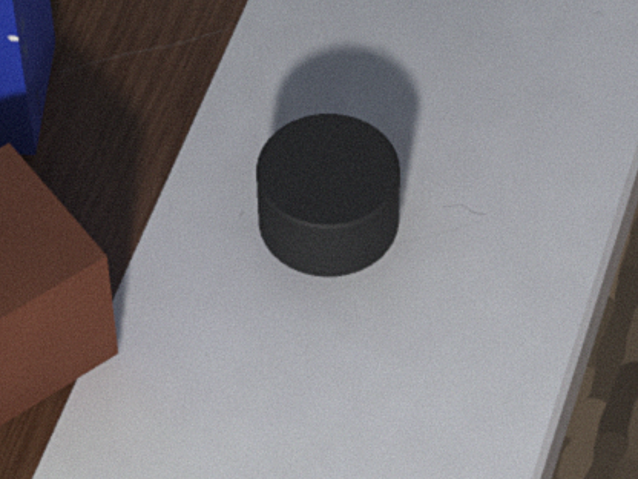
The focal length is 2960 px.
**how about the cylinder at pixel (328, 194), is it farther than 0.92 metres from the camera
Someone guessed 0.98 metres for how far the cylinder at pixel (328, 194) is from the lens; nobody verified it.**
No

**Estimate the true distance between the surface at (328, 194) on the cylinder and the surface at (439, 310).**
My estimate is 0.04 metres.

